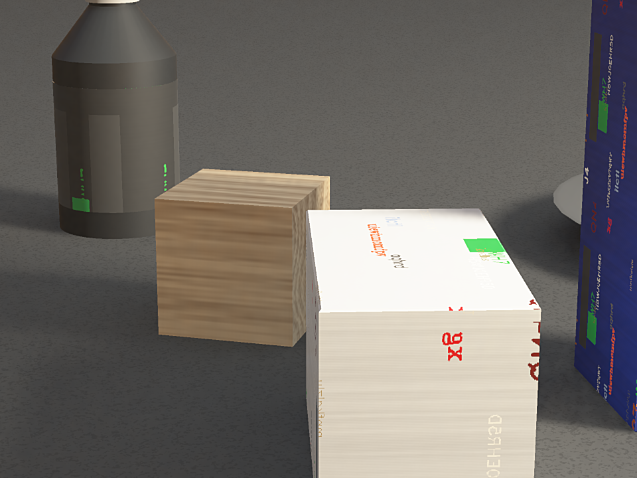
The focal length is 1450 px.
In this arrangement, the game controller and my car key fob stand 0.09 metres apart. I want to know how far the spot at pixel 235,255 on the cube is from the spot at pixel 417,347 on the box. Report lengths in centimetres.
20.3
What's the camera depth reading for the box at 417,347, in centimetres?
43.8
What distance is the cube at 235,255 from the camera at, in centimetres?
62.8
